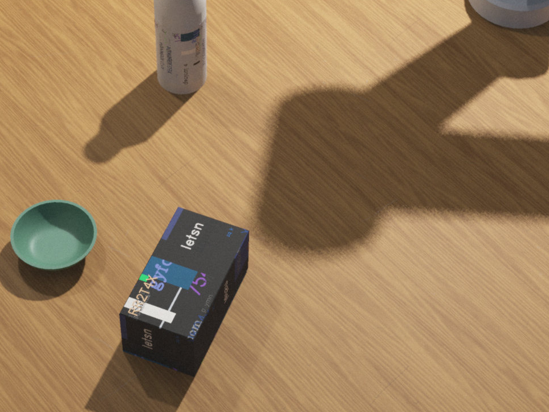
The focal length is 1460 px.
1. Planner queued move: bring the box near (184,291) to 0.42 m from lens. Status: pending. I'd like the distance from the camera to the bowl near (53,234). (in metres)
1.43 m.
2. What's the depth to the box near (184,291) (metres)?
1.32 m.
